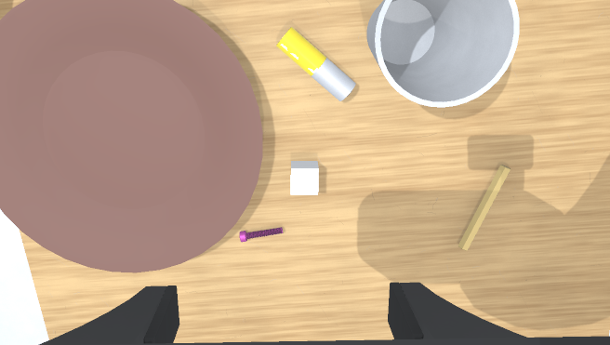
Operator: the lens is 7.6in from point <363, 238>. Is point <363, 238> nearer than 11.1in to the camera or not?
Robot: Yes.
